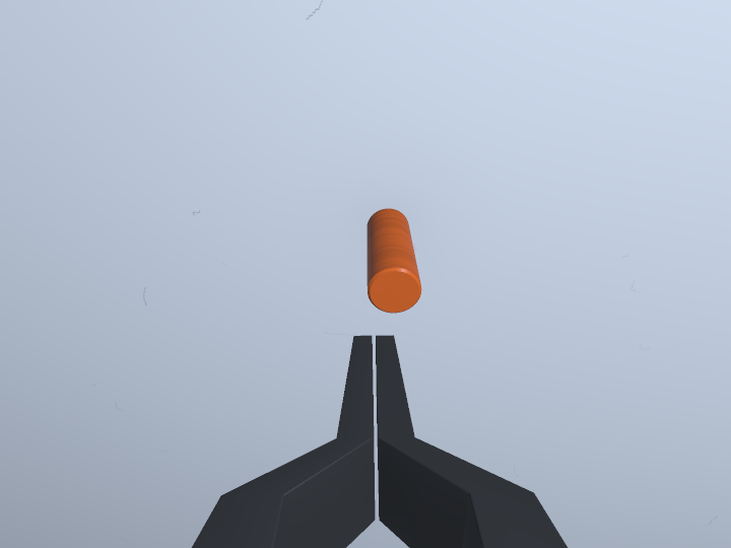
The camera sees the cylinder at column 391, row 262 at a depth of 5 inches.
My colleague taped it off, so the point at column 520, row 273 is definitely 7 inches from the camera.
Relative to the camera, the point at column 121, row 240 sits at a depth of 7 inches.
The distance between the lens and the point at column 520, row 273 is 7 inches.
